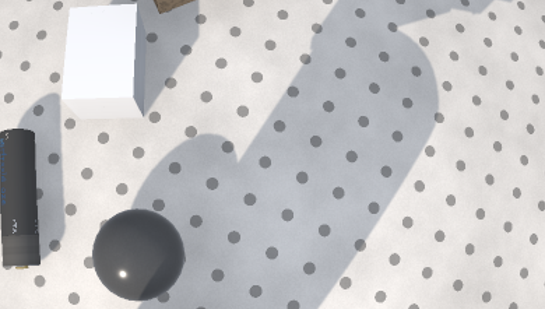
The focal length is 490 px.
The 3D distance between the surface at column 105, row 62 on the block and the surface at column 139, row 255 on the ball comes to 8.5 cm.
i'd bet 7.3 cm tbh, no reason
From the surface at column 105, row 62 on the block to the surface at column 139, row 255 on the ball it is 8.5 cm.
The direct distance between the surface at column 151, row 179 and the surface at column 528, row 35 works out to 23.7 cm.
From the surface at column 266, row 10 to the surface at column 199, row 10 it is 3.5 cm.
